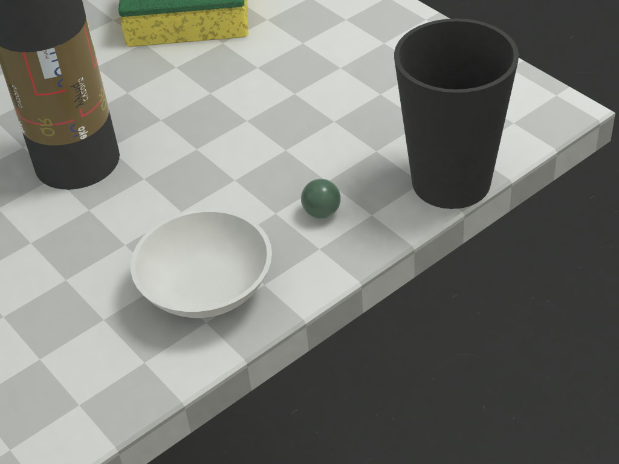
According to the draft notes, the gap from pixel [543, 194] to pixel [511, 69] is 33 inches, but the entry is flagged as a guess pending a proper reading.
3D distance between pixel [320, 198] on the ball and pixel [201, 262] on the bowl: 3.4 inches
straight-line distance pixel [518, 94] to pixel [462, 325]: 32.5 inches
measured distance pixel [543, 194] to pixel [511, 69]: 45.1 inches
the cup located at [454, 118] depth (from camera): 25.8 inches
